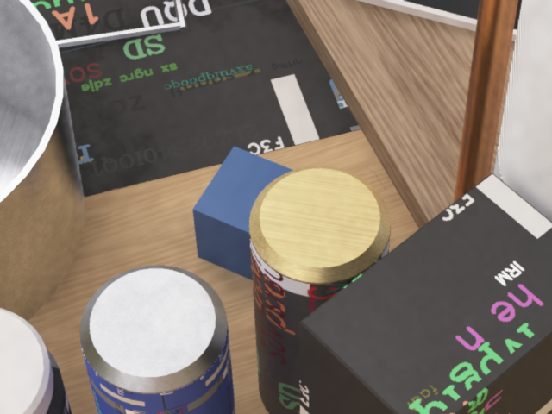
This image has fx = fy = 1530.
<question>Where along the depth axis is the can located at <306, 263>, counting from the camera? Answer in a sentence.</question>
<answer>Its depth is about 55.8 cm.</answer>
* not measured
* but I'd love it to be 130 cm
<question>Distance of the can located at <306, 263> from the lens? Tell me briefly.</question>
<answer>Estimated at 55.8 cm.</answer>
